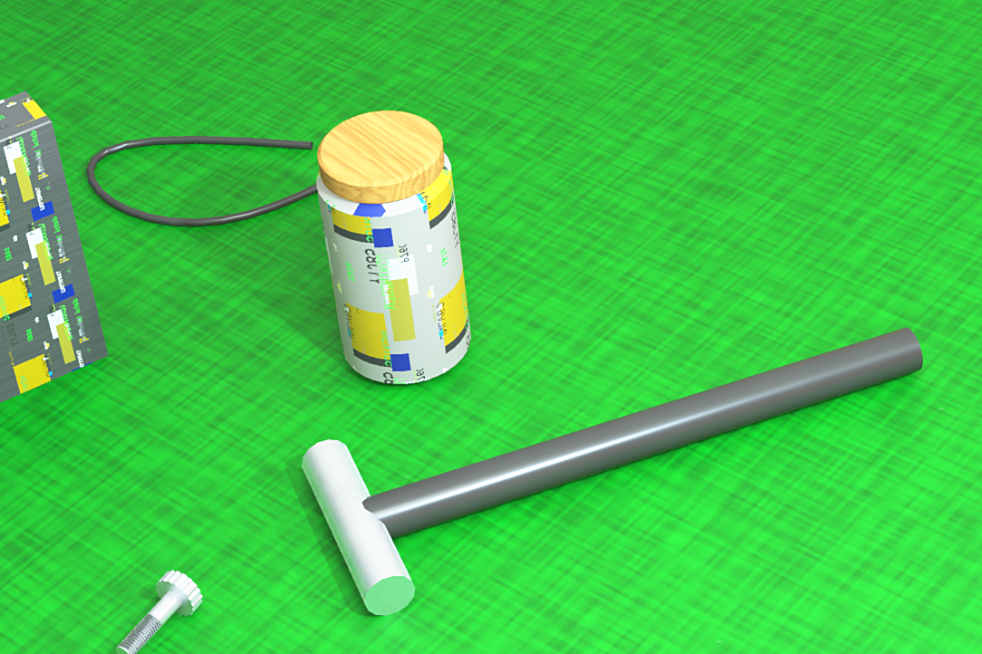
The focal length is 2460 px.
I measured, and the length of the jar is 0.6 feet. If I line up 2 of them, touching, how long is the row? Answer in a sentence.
Going by the figure you gave, it's 1.2 feet.
